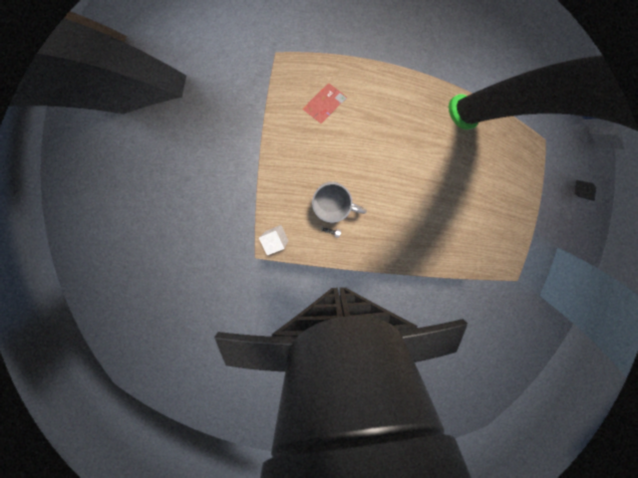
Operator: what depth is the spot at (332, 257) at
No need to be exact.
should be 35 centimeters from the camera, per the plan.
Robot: Somewhere near 49 centimeters.
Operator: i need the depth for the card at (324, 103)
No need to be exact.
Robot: Close to 38 centimeters.
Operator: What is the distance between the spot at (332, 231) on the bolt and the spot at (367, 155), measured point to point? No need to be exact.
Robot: It comes to 18 centimeters.
